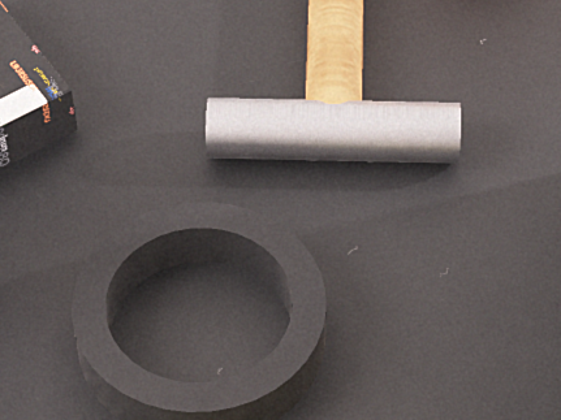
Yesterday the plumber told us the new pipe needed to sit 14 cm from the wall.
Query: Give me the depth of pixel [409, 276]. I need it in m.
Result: 0.807
